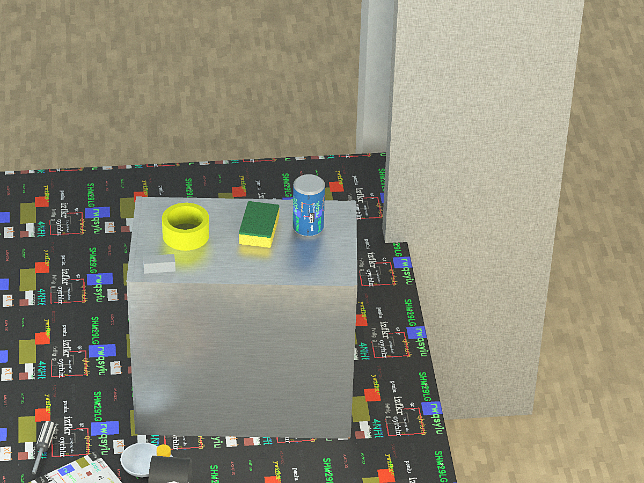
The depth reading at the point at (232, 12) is 6.9 m.
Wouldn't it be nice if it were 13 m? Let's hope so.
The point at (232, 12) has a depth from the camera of 6.9 m.
